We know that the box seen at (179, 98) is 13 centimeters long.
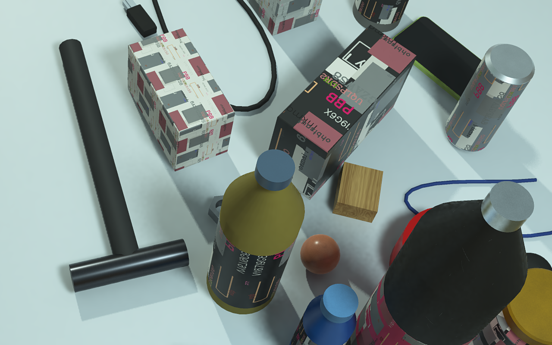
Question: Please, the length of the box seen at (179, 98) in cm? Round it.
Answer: 13 centimeters

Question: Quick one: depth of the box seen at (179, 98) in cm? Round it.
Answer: around 78 centimeters

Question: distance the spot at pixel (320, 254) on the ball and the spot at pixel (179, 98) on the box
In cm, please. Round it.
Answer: around 19 centimeters

